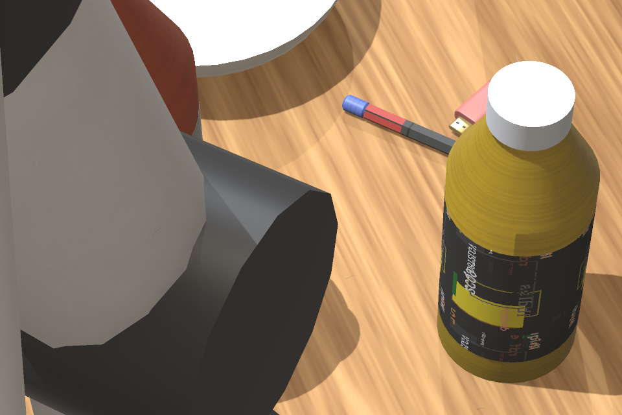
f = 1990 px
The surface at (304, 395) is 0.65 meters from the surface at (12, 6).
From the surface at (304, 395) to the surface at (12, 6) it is 0.65 meters.
